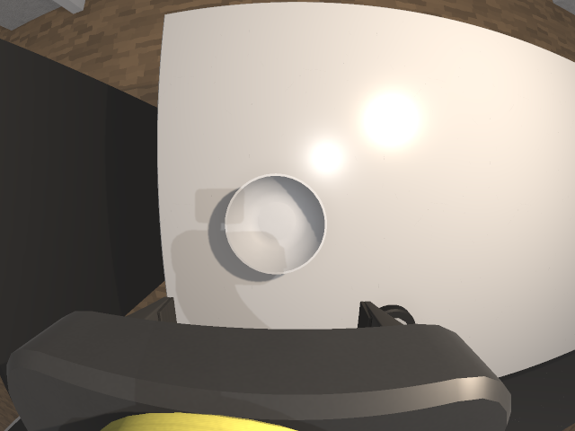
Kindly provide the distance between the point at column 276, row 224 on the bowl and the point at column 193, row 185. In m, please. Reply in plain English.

About 0.136 m apart.

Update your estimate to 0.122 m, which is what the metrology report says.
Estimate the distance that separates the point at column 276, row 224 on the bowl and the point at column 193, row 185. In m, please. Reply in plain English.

Based on your figure, 0.122 m.

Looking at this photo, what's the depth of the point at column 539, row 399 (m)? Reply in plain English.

0.459 m from the camera.

